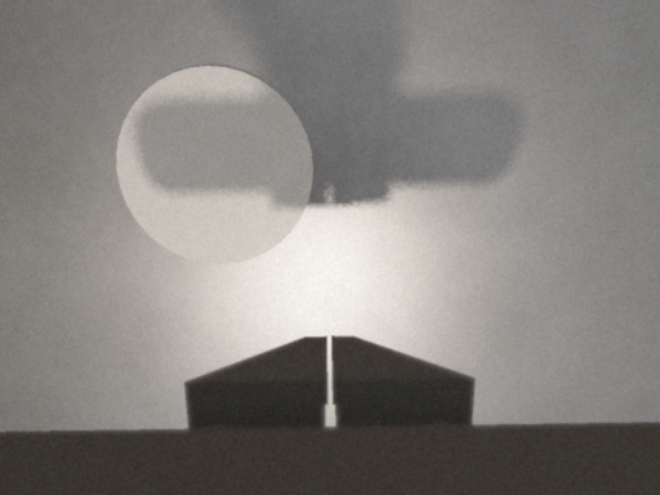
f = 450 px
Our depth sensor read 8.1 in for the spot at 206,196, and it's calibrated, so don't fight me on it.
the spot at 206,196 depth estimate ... 8.1 in
